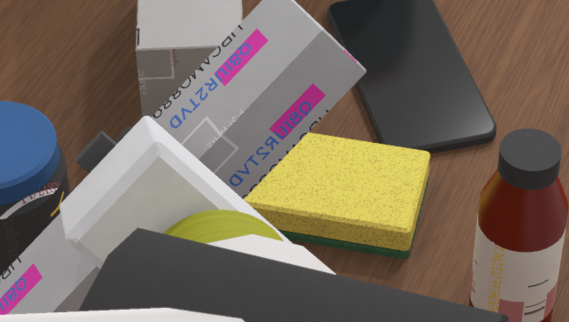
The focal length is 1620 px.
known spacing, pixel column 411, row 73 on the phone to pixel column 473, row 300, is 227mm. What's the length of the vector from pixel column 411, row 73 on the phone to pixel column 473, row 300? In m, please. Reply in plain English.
Between pixel column 411, row 73 on the phone and pixel column 473, row 300, the distance is 0.227 meters.

